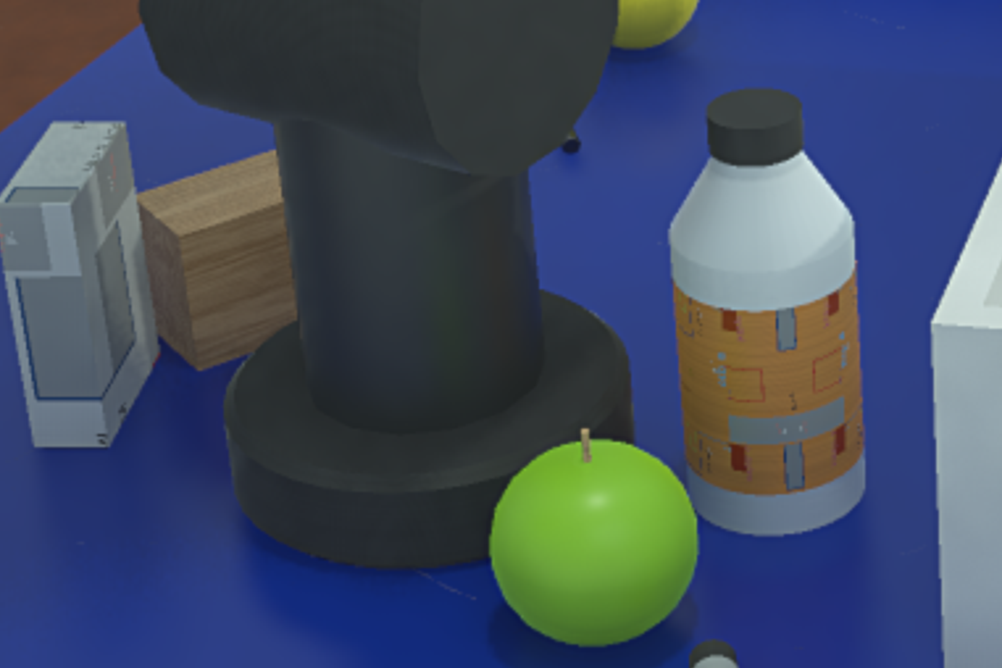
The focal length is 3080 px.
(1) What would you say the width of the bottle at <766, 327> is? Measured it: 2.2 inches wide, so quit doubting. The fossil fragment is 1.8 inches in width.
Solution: 2.2 inches
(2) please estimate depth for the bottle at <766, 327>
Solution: 37.5 inches
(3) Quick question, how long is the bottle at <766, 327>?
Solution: 5.6 inches
